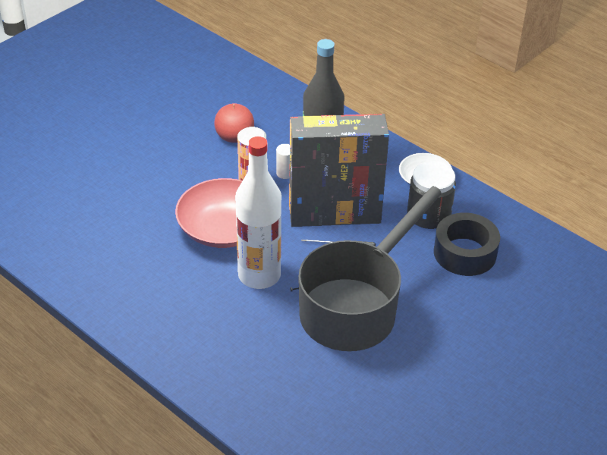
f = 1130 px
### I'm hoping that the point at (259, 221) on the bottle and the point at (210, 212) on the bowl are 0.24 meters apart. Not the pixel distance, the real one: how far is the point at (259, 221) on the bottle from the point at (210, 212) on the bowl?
Approx. 0.26 meters

